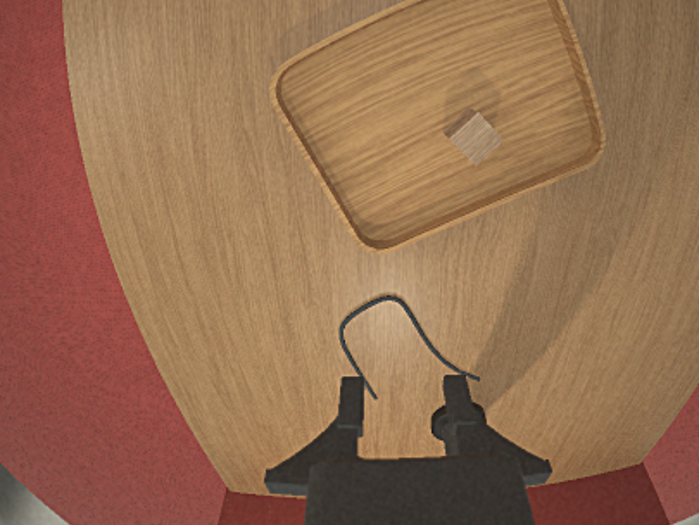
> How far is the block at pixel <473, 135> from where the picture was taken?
roughly 30.9cm
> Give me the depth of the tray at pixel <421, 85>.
roughly 32.3cm
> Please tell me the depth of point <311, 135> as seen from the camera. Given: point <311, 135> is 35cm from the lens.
35cm
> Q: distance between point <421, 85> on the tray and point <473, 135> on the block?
roughly 6.9cm
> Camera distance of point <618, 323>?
roughly 43.9cm
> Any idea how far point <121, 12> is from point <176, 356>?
roughly 45.7cm
